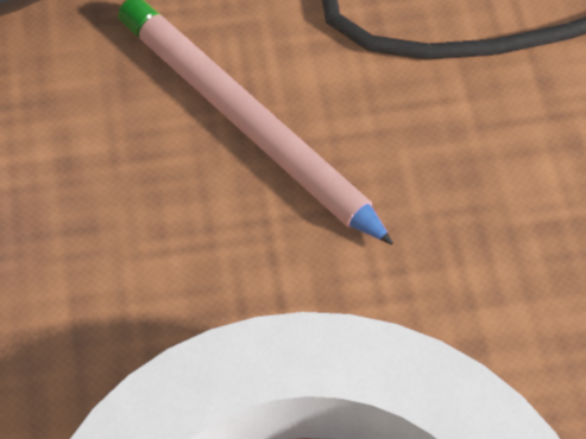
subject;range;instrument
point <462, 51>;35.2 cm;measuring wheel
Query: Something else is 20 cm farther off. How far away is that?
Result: Going by the figure you gave, it's 55.2 cm.
